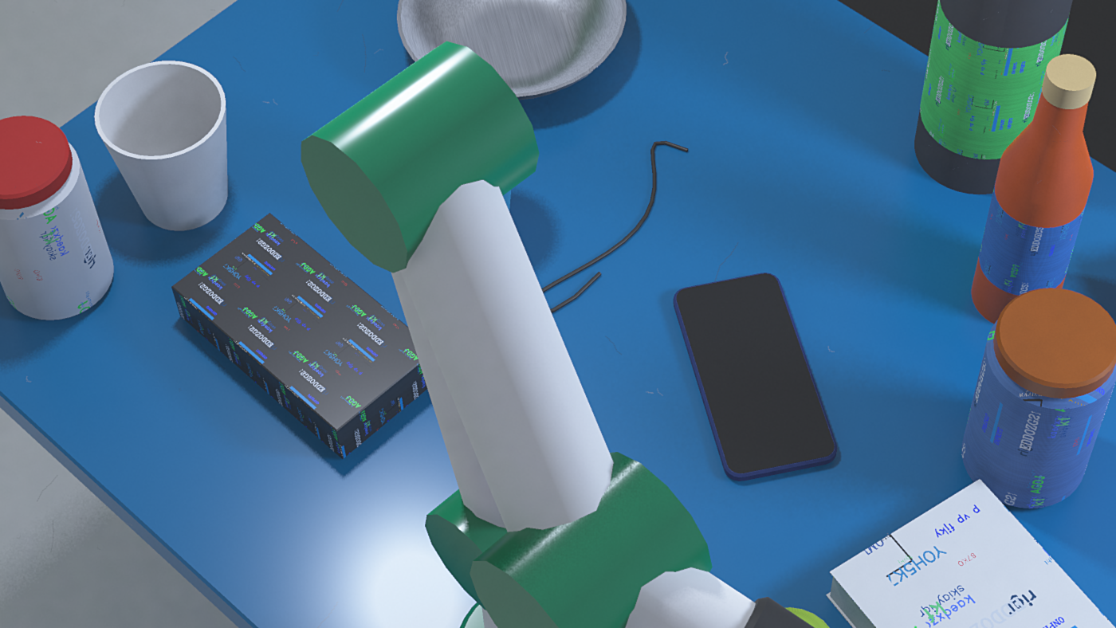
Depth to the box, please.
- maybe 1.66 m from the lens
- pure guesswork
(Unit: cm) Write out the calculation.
Physical span: about 9.6 cm
Opposite edges: (258, 384), (350, 280)
Span in the image = sqrt((350 - 258)^2 + (384 - 280)^2) = 139 px
Focal length: about 2080 px
Depth = focal length * physical span / span in the image = 2080 * 9.6 / 139 = 143.7 cm
